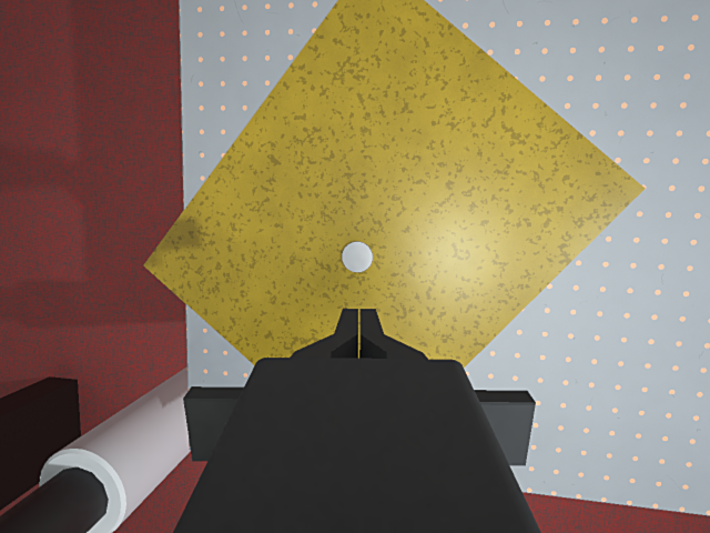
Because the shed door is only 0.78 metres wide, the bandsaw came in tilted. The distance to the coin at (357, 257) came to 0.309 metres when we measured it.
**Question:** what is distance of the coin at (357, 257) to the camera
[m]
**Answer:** 0.309 metres

